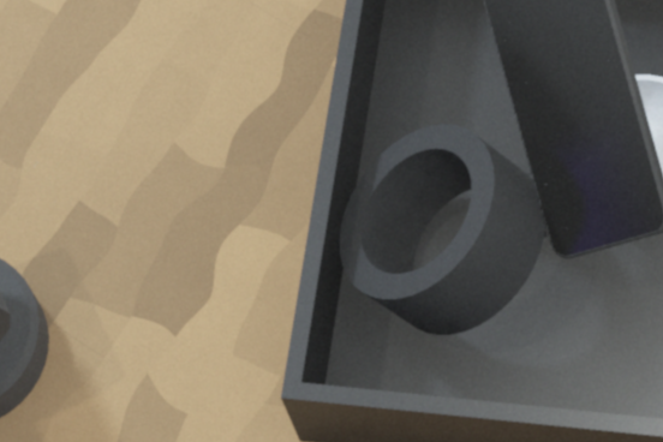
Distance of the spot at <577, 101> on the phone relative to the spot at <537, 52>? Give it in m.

Just about 0.04 metres.

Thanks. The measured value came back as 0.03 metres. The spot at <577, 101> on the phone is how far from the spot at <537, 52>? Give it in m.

It comes to 0.03 metres.

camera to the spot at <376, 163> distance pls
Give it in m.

That's 1.38 metres.

